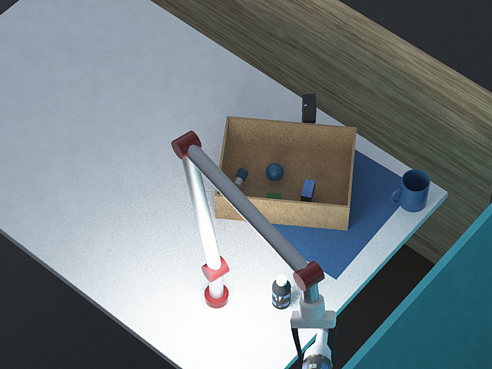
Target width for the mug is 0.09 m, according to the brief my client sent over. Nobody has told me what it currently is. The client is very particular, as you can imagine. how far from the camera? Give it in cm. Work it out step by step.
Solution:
Actual size ≈ 9.4 cm
Opposite edges: (401, 183), (427, 198)
Size in the image = √((427 − 401)² + (198 − 183)²) = 30 px
Focal length ≈ 1420 px
Depth = focal length × actual size ÷ size in the image = 1420 × 9.4 ÷ 30 = 444.9 cm
